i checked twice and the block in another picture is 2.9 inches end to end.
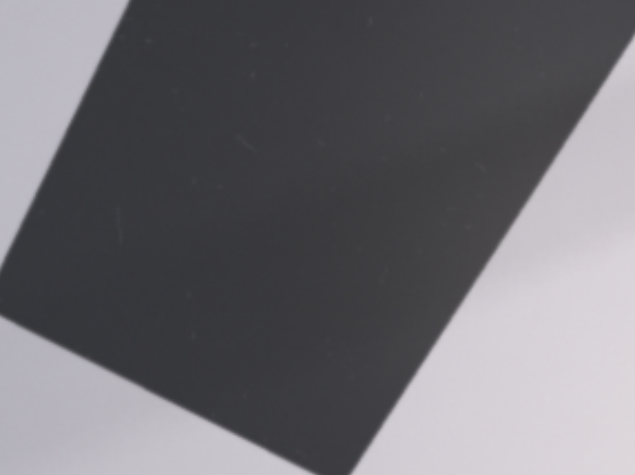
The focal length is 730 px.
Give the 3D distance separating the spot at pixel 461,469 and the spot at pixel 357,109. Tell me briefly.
Roughly 8.5 inches.
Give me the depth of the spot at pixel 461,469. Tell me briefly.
That's 16.7 inches.
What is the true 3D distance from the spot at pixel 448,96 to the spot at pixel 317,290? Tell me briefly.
My estimate is 4.9 inches.
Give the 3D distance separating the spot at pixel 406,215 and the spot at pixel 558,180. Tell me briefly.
I'd say 3.3 inches.
